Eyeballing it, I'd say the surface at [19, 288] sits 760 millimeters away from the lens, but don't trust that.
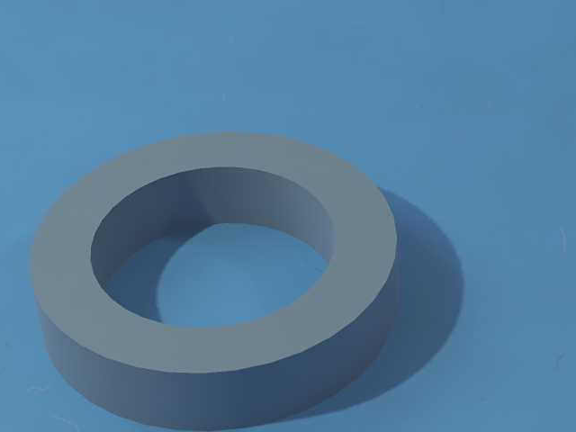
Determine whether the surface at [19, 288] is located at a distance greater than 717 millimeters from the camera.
No

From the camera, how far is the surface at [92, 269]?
565 millimeters

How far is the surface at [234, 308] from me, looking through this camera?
583 millimeters

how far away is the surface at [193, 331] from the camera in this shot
541 millimeters

